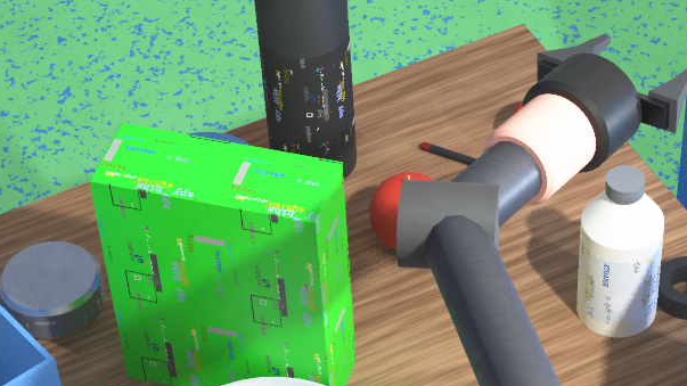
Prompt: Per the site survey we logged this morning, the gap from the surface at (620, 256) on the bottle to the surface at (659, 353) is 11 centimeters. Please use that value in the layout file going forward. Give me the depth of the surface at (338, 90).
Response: 185.6 centimeters

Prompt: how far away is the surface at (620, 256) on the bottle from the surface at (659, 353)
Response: 11 centimeters

